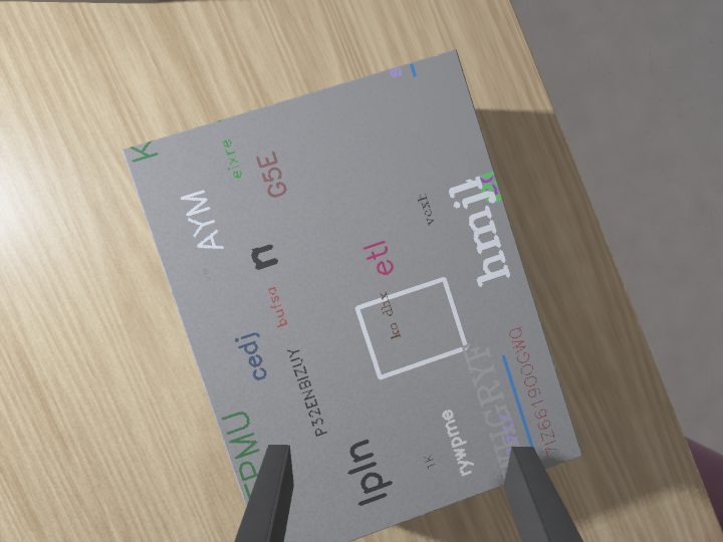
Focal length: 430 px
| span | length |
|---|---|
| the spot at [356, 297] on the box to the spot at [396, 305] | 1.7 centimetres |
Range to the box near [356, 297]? The camera is 17.9 centimetres from the box near [356, 297].
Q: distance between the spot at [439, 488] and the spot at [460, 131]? Straight line: 15.3 centimetres.
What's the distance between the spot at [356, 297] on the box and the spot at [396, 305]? Straight line: 1.7 centimetres.
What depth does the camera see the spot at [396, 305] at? That's 18 centimetres.
